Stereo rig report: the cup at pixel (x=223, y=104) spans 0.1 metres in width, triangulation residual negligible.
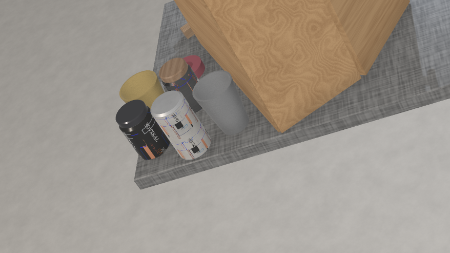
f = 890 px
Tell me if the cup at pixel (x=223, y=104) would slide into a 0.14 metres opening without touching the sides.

yes

